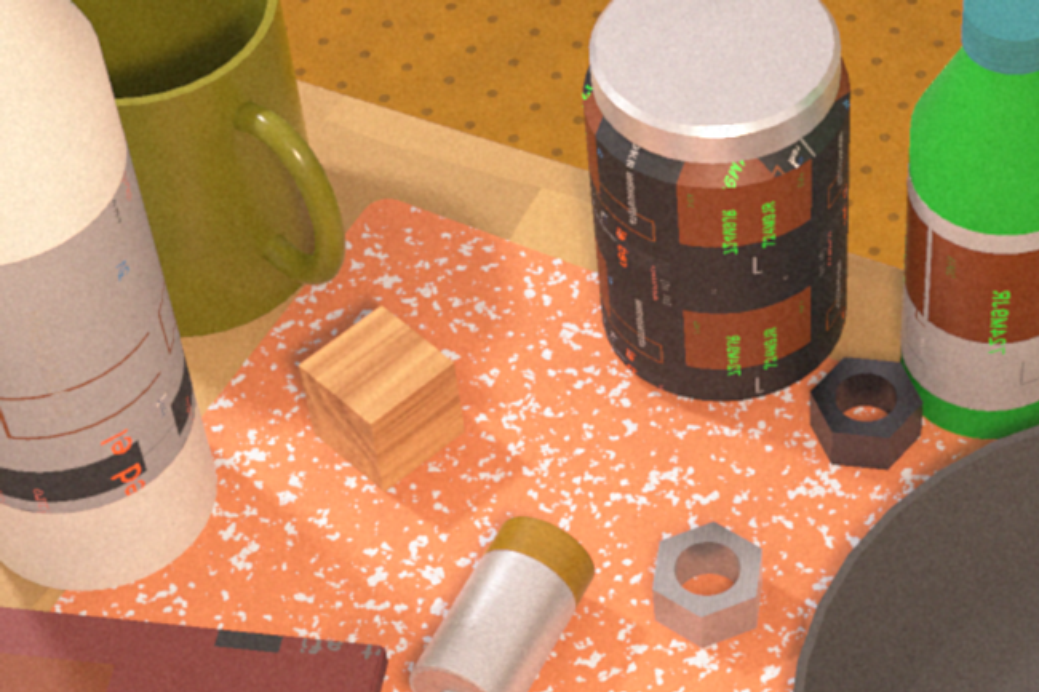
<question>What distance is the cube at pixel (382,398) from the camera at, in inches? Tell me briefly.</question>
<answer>Somewhere near 34.7 in.</answer>
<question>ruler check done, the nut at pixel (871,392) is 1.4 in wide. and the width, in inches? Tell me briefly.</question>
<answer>The answer is 1.4 in.</answer>
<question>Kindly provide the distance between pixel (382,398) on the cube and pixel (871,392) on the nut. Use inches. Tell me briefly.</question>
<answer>6.2 in</answer>
